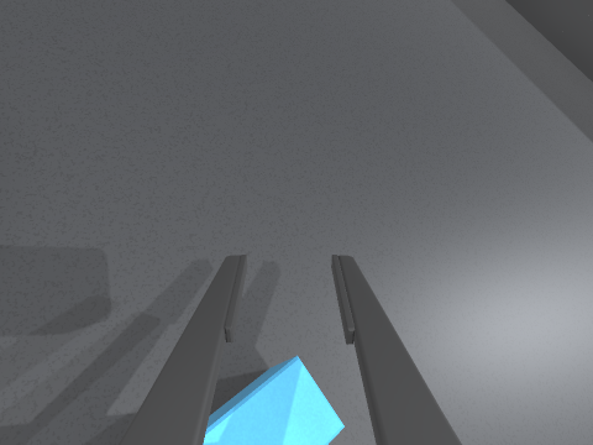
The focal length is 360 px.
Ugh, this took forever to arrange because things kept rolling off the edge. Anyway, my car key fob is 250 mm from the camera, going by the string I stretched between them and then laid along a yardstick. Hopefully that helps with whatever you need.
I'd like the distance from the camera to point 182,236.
About 153 mm.
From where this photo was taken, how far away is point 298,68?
Looks like 244 mm.
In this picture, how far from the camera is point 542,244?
About 249 mm from the camera.
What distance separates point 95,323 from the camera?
Around 124 mm.
